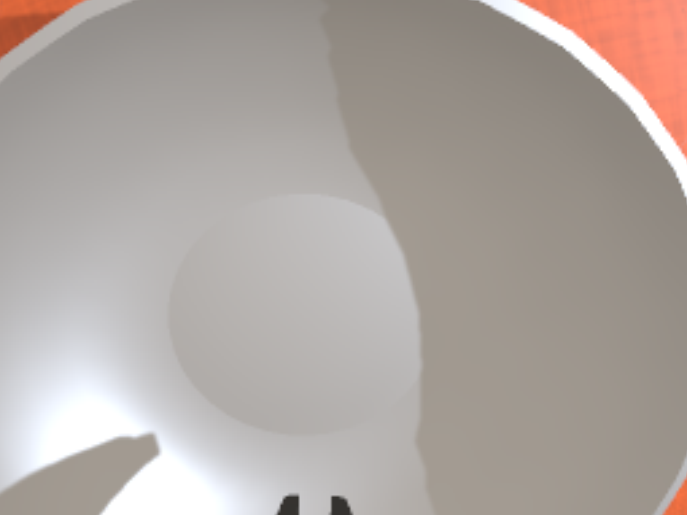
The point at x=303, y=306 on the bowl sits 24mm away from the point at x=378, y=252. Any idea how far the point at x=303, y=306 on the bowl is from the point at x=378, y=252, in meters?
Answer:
0.024 m
